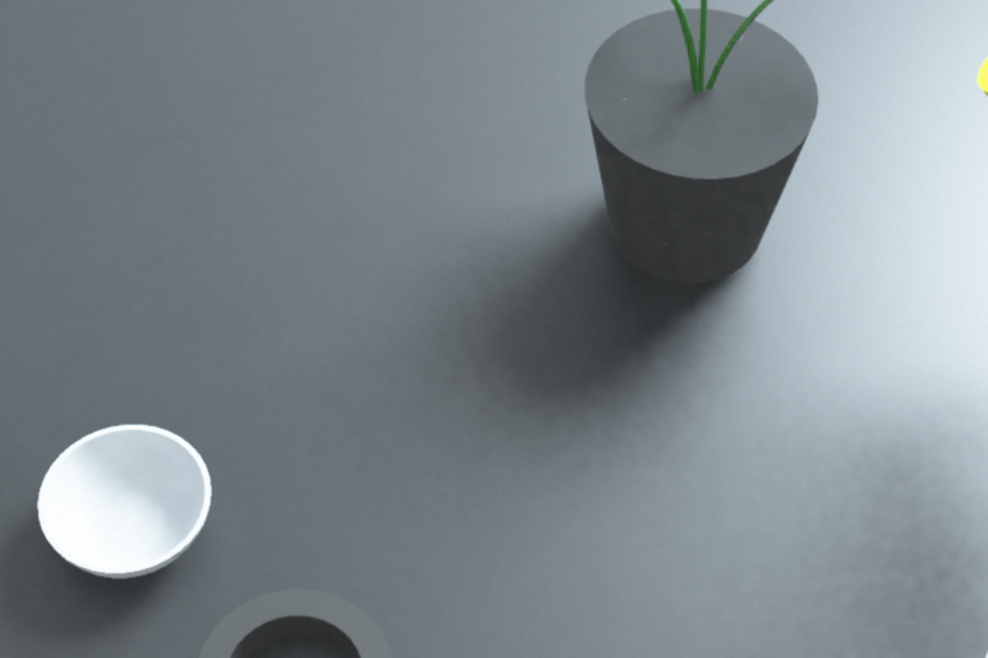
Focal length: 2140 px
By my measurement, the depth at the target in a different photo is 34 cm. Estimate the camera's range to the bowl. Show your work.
Physical span ≈ 9.8 cm
Edge pixels: (39, 501), (209, 501)
Span in pixels = 209 − 39 = 170 px
Depth = focal length × physical span ÷ span in pixels = 2140 × 9.8 ÷ 170 = 123.4 cm
